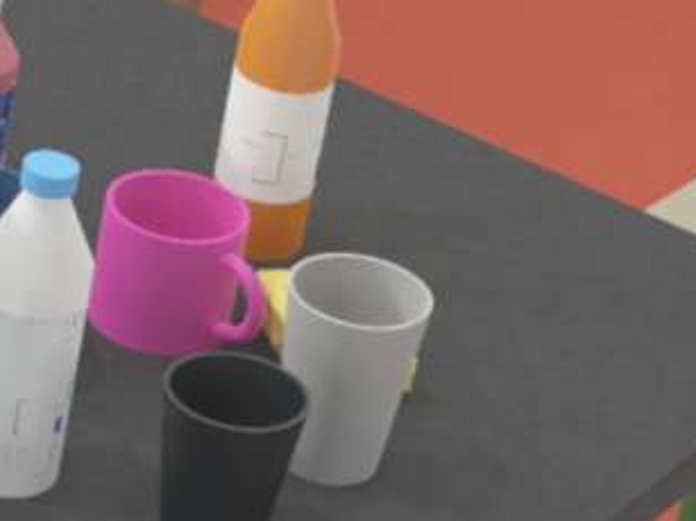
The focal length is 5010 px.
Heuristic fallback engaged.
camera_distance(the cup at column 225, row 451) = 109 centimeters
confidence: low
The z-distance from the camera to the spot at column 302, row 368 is 278 centimeters.
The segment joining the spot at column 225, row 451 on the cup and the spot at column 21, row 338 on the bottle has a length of 13 centimeters.
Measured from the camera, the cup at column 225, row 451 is 268 centimeters away.
